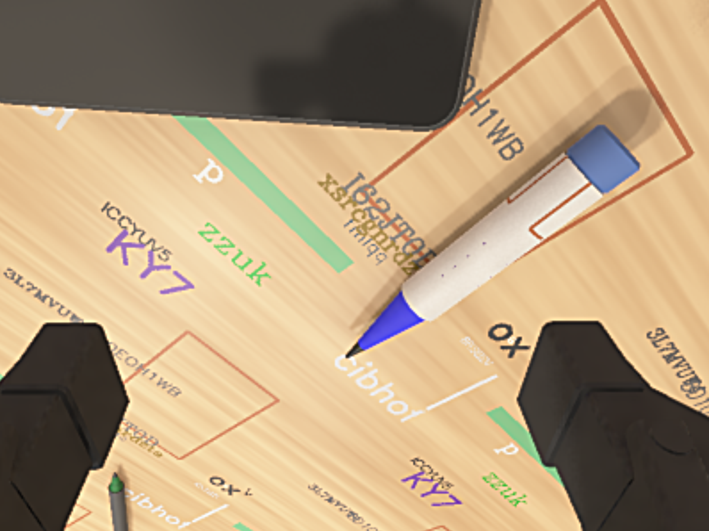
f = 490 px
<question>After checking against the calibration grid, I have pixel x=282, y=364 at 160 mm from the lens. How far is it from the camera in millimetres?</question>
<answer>160</answer>
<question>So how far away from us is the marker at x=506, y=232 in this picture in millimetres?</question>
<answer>114</answer>
